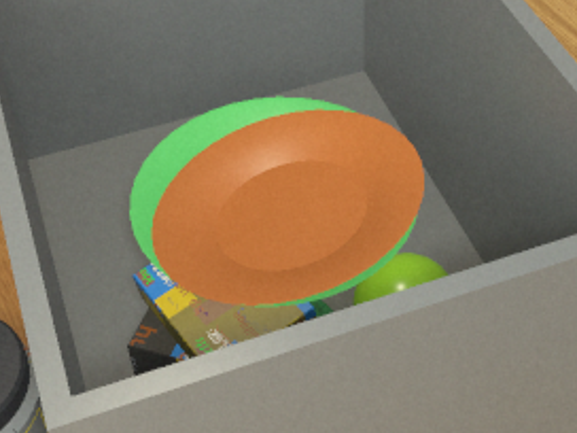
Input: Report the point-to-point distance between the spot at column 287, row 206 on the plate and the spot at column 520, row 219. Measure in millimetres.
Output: 144
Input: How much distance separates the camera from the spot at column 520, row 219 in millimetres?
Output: 682
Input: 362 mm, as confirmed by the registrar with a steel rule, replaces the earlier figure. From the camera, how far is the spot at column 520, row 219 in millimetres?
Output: 362
